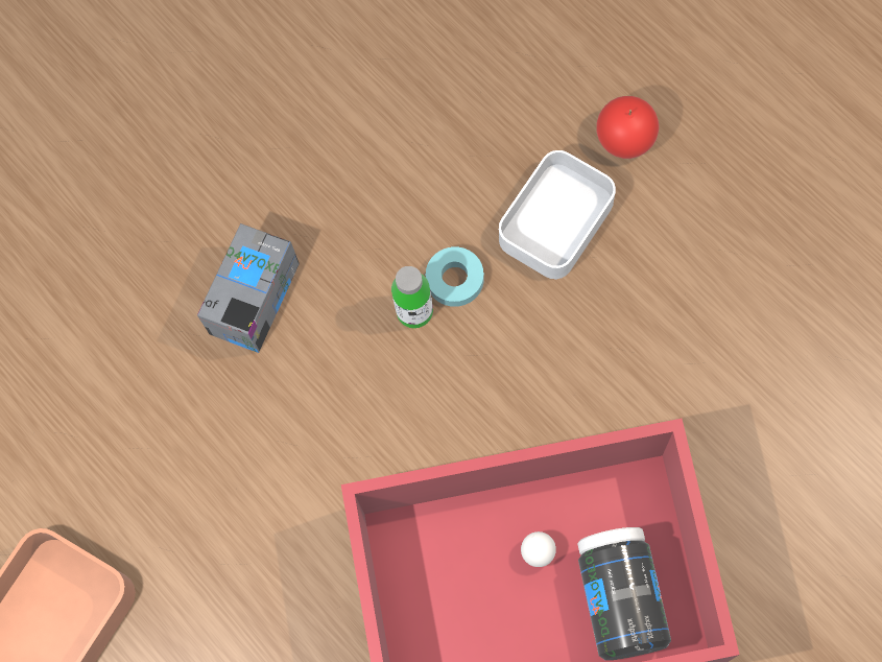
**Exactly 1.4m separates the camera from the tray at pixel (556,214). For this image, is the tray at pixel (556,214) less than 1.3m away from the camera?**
Nope.

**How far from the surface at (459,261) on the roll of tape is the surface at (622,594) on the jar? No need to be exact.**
0.4m.

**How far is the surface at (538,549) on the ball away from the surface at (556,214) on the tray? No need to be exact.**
0.3m.

